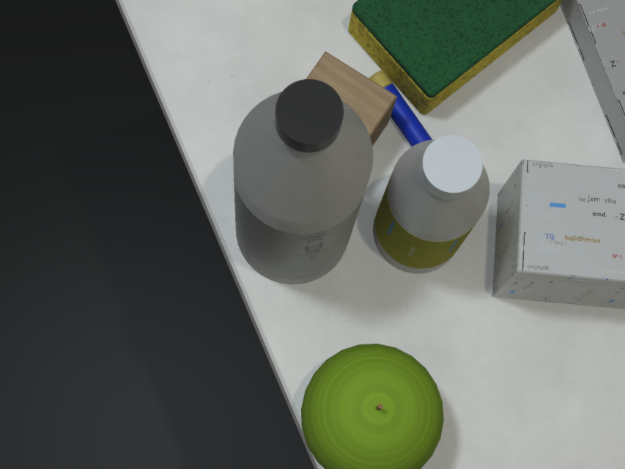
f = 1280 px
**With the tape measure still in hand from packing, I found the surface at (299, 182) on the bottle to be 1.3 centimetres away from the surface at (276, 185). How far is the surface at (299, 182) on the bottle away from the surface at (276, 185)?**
1.3 centimetres

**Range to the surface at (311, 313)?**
78.3 centimetres

